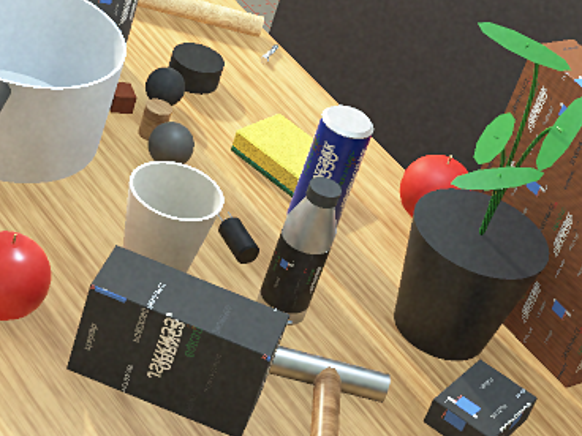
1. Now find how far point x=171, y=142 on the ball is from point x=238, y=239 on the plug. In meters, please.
0.14 metres
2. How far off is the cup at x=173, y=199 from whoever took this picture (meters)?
1.67 metres
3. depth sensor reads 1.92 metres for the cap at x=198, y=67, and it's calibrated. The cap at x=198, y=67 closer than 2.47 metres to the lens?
yes
